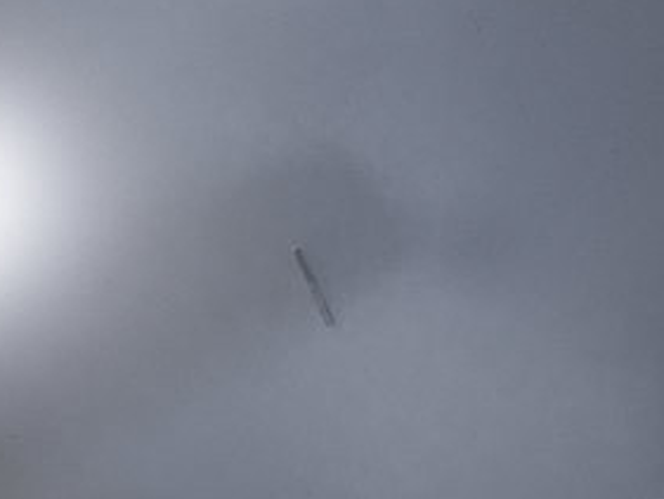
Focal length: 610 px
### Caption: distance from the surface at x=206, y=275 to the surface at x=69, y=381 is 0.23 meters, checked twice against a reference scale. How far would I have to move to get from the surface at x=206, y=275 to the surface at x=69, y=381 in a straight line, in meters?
0.23 meters.

